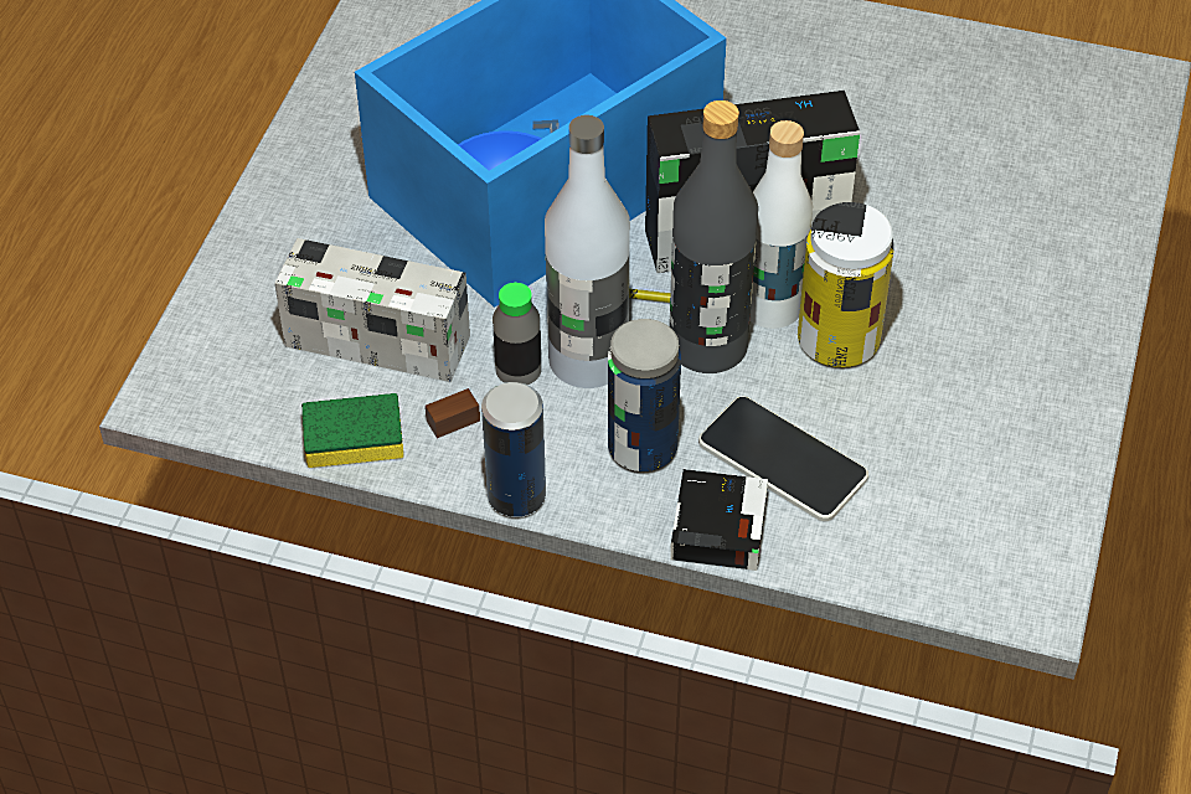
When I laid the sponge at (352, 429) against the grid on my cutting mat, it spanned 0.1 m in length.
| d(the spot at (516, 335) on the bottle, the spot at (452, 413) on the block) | 0.11 m. |
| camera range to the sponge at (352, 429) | 2.3 m. |
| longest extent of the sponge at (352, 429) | 0.1 m. |
